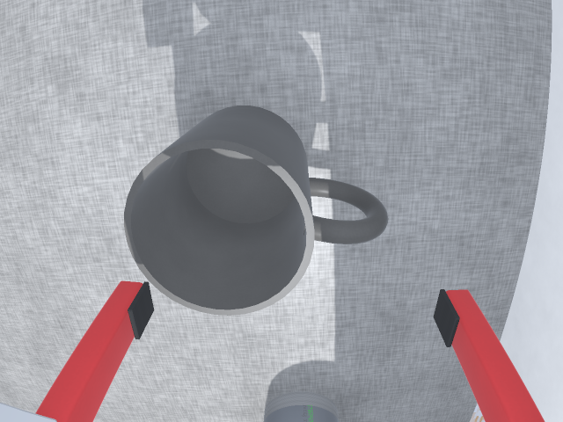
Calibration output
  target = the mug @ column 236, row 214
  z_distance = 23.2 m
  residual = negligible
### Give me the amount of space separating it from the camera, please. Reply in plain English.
About 23.2 centimetres, going by the photo. Is 23.2 m a typo?

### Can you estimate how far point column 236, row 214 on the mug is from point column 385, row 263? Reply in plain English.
Around 10.2 centimetres.

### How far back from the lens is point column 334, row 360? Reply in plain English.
About 28.2 centimetres.

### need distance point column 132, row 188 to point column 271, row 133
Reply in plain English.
6.3 centimetres

